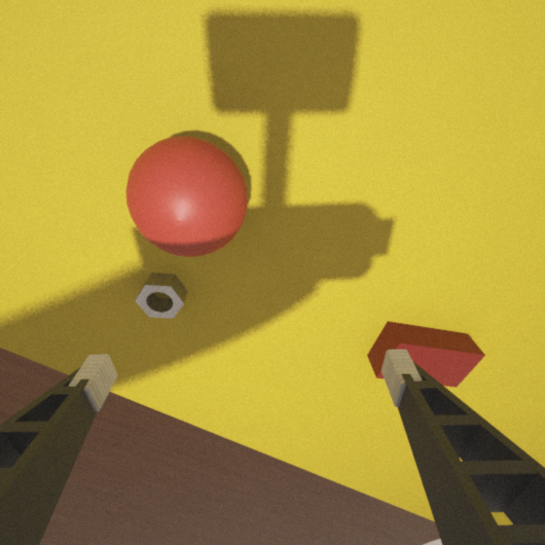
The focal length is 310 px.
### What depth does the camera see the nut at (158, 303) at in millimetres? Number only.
250

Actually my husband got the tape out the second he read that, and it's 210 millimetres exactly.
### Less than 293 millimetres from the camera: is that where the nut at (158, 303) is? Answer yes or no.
yes

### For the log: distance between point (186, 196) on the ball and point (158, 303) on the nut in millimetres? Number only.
111

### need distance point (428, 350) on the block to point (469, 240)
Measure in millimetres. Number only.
85

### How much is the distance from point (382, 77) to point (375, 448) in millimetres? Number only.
368

